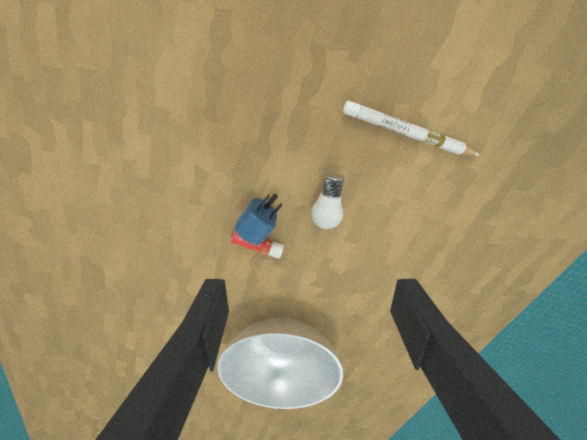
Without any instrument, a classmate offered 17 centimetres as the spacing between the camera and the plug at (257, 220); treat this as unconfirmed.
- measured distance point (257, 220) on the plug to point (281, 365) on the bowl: 23 centimetres.
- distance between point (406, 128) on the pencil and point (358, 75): 5 centimetres.
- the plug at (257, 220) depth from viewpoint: 22 centimetres.
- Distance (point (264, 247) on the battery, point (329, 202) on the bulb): 8 centimetres.
